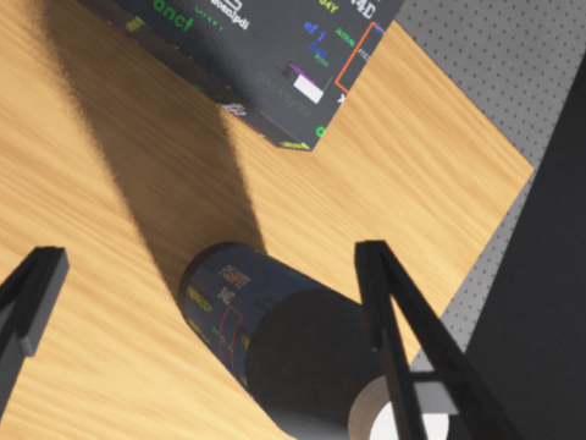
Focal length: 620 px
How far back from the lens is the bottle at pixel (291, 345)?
Depth: 229mm.
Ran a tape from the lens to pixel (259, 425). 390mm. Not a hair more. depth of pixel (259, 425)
From what you told me, 390mm.
